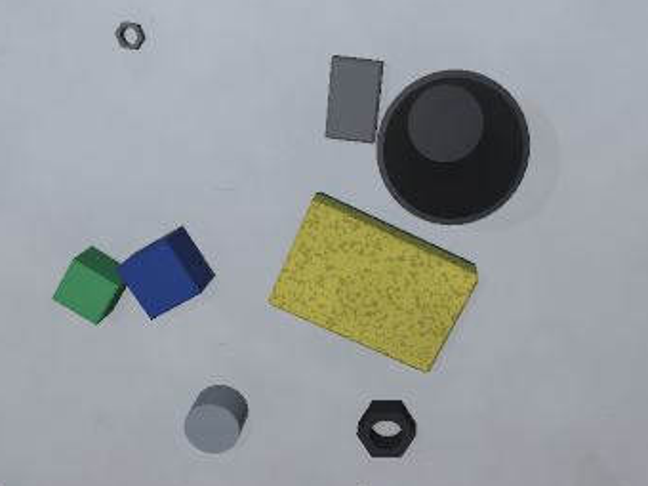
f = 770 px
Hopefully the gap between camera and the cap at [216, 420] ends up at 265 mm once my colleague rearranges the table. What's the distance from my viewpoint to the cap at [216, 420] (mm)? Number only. 465
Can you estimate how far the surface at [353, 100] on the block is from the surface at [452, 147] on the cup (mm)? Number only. 62
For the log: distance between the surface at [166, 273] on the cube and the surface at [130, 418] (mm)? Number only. 125
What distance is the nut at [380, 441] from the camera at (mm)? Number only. 479
